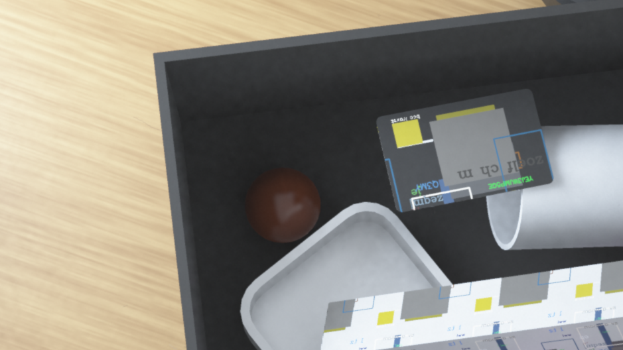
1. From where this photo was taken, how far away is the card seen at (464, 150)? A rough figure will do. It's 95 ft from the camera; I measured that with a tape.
About 4 ft, going by the photo. Is 95 ft a typo?
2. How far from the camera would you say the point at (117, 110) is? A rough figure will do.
5 ft
